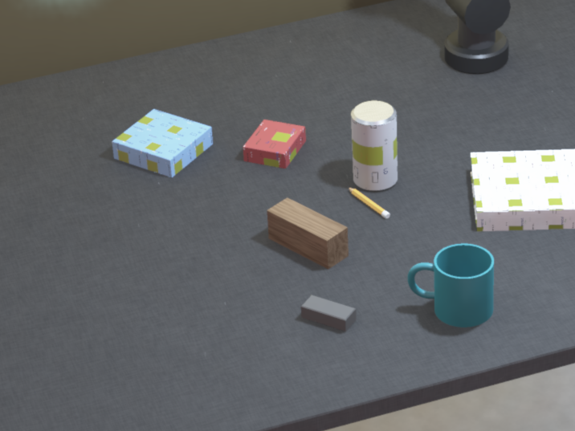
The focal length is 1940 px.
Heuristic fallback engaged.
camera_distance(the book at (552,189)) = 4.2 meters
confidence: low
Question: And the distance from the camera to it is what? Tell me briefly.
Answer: 2.8 meters, roughly.

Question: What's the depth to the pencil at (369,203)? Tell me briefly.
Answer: Roughly 2.8 meters.

